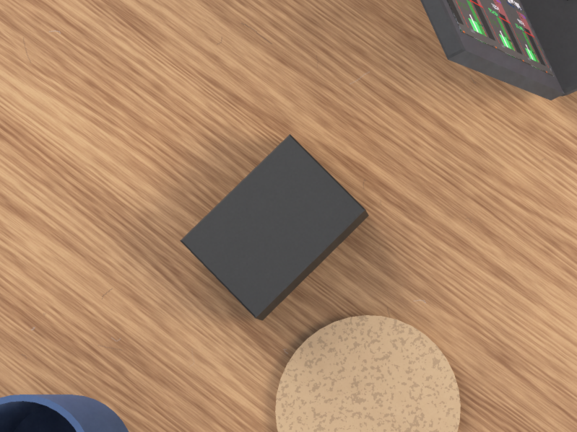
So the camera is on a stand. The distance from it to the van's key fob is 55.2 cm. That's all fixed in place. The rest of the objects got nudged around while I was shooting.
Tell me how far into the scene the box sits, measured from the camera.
~79.1 cm
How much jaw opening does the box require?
~7.6 cm
